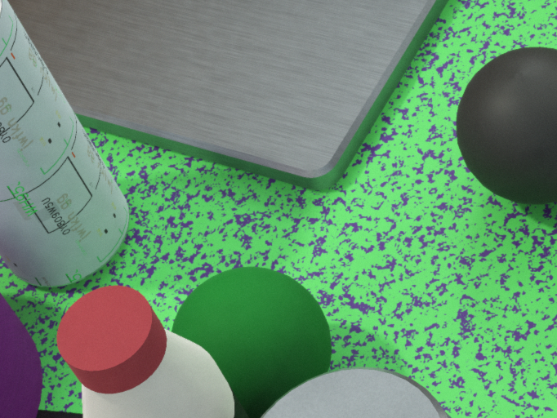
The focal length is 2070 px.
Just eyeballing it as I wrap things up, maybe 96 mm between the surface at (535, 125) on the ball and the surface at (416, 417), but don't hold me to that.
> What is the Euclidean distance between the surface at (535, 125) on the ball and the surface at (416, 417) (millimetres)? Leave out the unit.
153
